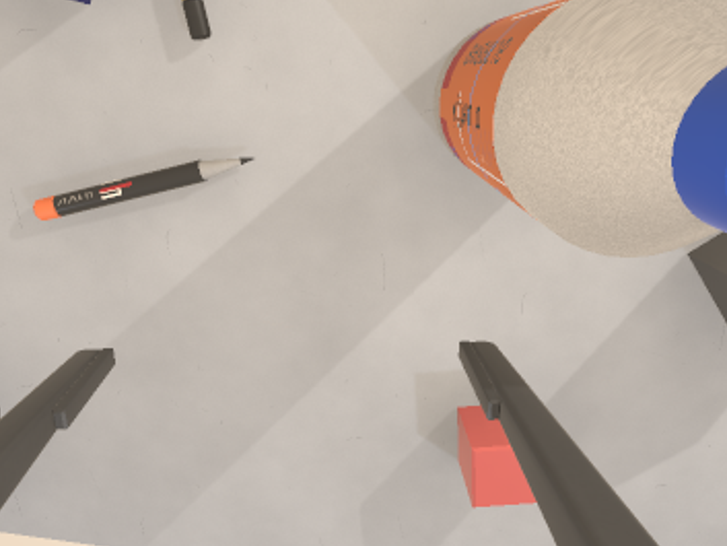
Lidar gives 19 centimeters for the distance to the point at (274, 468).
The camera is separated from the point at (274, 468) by 19 centimeters.
